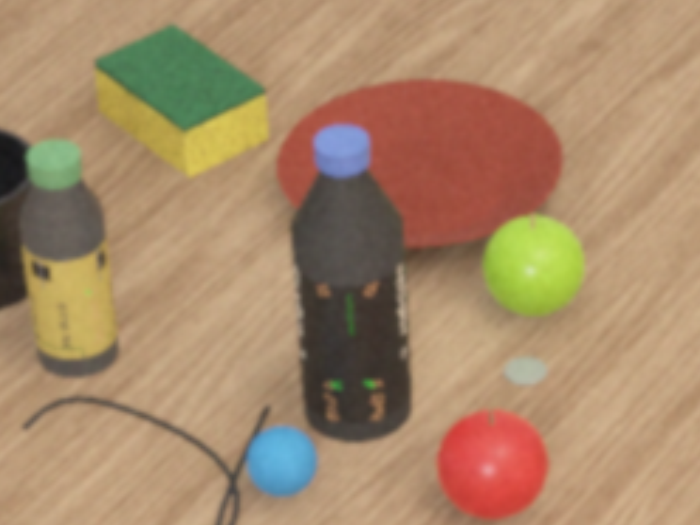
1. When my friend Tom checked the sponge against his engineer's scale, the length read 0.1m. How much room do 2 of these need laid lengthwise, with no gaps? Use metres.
0.2
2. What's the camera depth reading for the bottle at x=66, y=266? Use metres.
1.93
